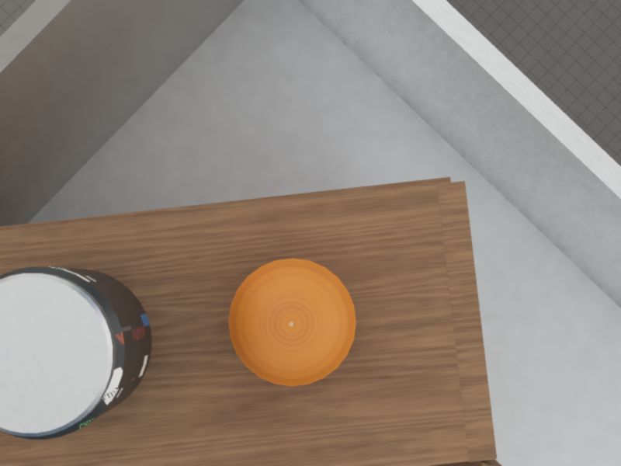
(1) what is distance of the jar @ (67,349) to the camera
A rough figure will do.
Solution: 67 cm
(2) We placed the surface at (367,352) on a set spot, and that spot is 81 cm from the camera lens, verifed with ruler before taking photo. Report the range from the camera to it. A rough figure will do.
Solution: 81 cm
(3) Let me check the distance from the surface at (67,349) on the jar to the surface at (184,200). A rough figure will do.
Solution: 92 cm
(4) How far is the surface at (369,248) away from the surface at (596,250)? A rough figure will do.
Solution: 64 cm
